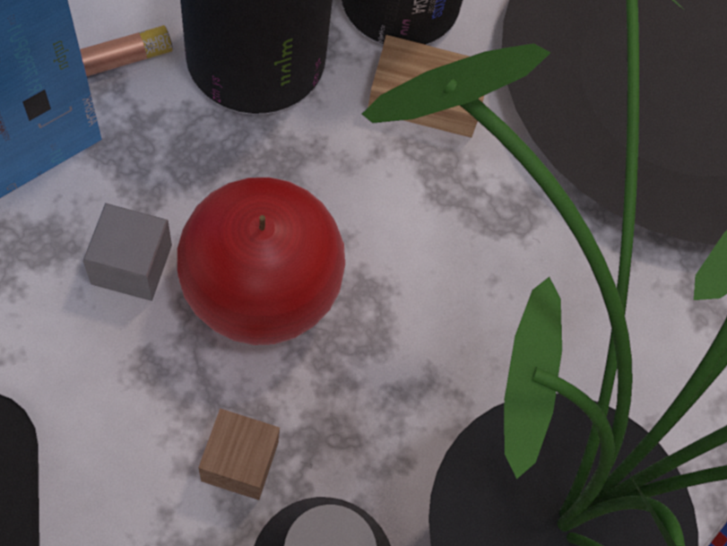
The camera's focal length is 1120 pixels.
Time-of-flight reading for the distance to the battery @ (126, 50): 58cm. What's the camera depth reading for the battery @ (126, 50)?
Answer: 58cm
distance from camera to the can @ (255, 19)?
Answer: around 50.6cm
